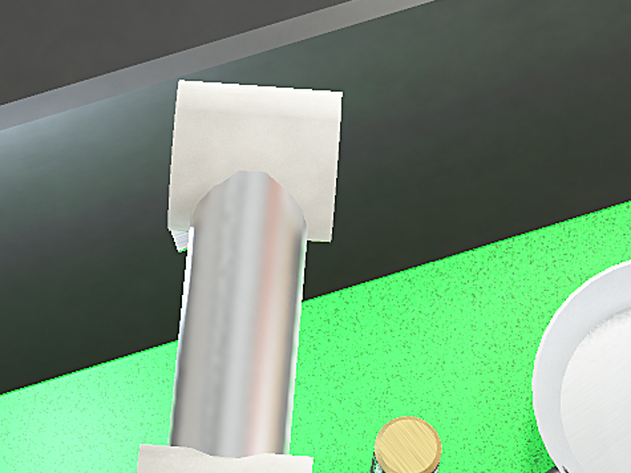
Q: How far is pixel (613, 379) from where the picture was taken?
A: 3.13 m
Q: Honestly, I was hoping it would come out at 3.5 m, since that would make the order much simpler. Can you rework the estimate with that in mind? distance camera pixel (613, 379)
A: 3.13 m
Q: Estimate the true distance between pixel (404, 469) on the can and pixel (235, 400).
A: 0.53 m
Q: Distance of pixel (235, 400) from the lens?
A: 2.46 m
